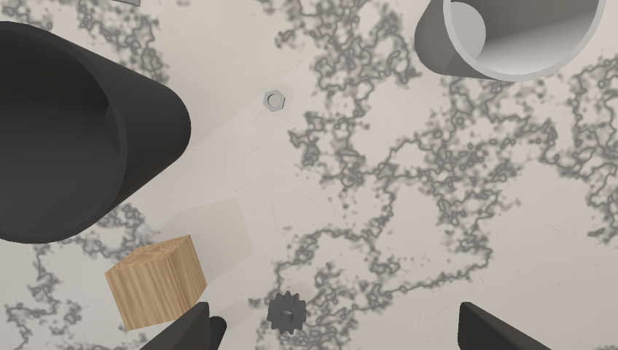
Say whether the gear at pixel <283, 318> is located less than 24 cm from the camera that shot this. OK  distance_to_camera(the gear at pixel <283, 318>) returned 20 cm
yes
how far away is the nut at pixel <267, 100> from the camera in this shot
17.8 cm
